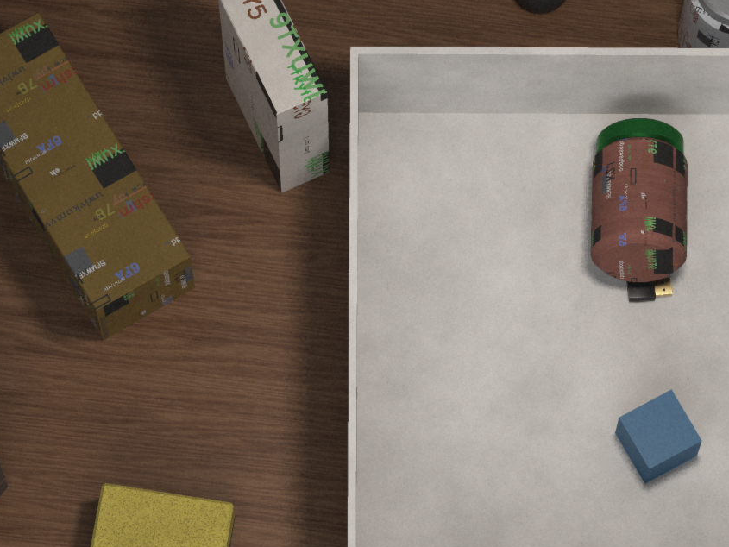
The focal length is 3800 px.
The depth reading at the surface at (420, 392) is 2.59 meters.
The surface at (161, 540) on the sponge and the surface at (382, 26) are 0.41 meters apart.
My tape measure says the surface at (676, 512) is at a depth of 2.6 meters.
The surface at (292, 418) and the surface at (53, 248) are 0.2 meters apart.
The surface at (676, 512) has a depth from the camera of 2.6 meters.
